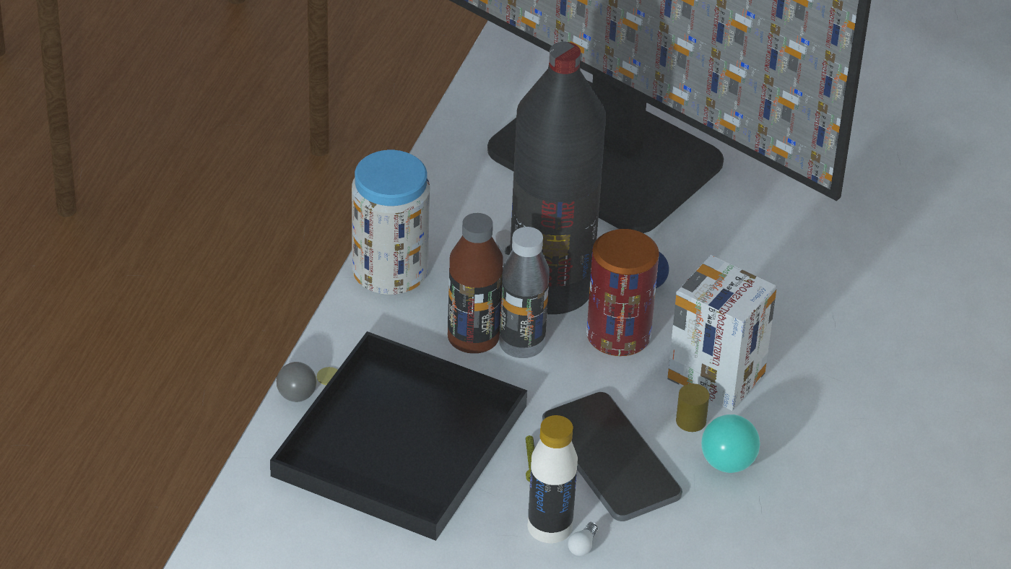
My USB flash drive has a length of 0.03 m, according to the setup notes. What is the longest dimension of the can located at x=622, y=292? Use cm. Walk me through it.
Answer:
Distance ≈ 288.5 cm
Endpoints: (617, 355), (627, 229)
Apparent size = √((627 - 617)² + (355 - 229)²) = 126 px
Focal length ≈ 2880 px
True size = distance × apparent size / focal length = 288.5 × 126 / 2880 = 12.6 cm
